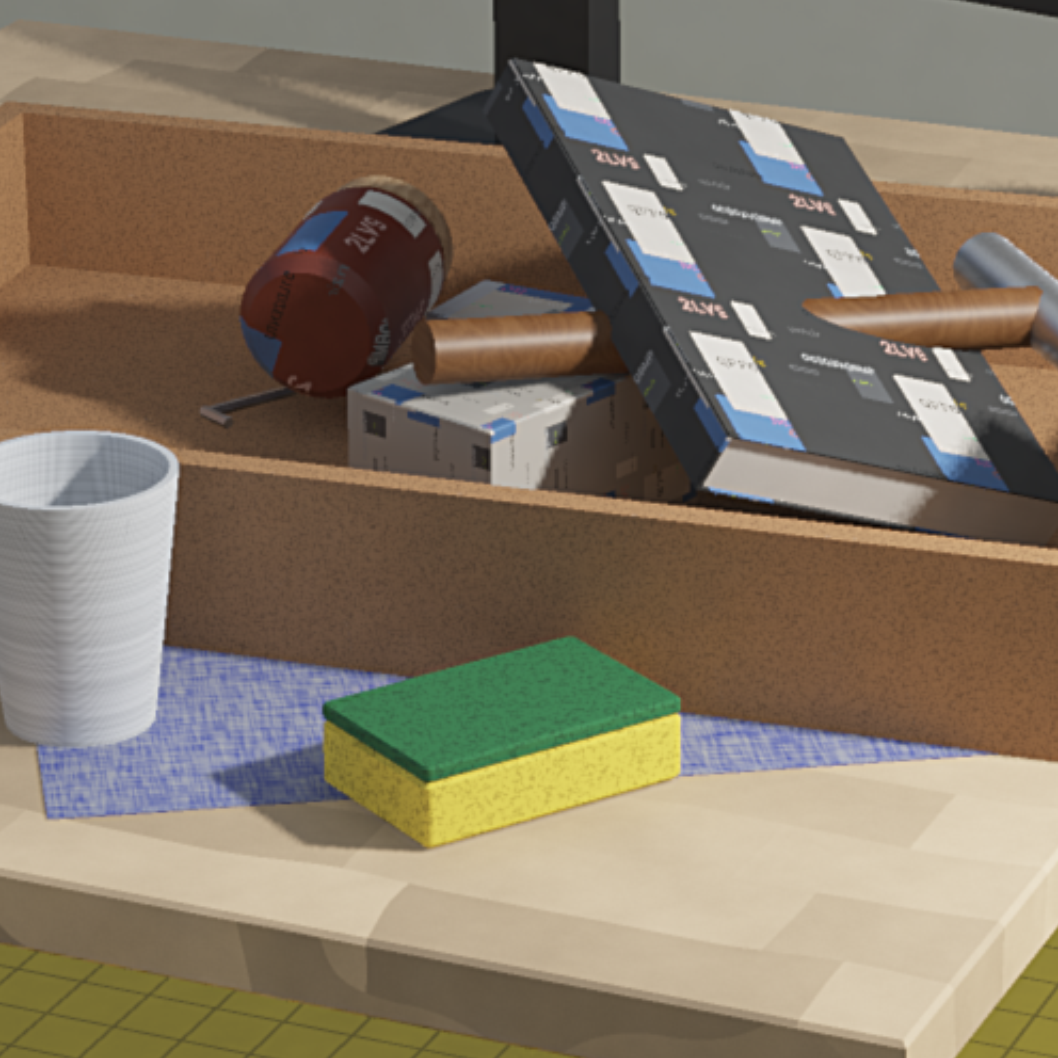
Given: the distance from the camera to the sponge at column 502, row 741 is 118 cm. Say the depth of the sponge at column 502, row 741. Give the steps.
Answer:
Distance = 118.0 cm (your figure)
No estimate is needed, so the answer is 118.0 cm.
